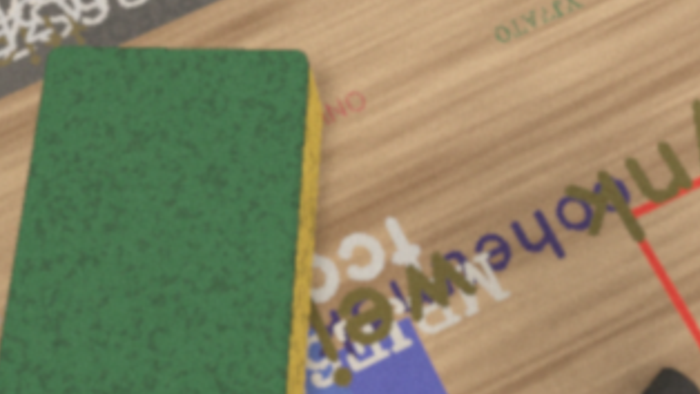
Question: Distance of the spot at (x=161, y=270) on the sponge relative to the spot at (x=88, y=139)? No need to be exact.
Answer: Around 3cm.

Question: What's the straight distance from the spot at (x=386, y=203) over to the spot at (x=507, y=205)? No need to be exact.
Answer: Around 3cm.

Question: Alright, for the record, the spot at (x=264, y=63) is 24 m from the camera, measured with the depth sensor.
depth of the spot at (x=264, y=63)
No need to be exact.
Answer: About 24cm, going by the photo. Is 24 m a typo?

